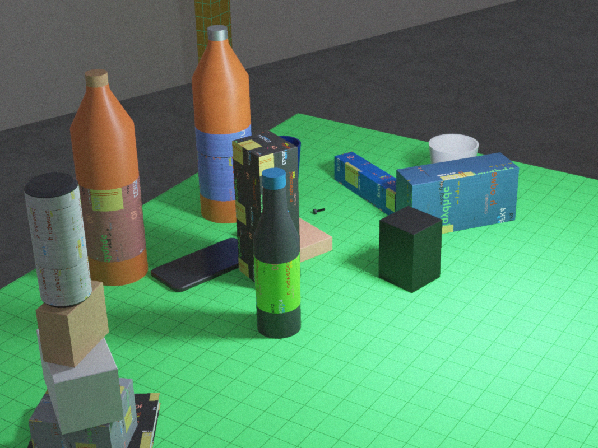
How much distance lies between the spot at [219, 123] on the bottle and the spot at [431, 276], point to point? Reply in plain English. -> 15.9 in or so.
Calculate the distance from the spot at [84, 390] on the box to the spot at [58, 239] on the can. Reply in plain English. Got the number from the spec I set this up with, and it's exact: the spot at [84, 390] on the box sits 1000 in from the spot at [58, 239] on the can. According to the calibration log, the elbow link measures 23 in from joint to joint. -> 1000 in can't be right. It looks like about 6.6 in.
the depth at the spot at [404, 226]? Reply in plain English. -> About 60.8 in.
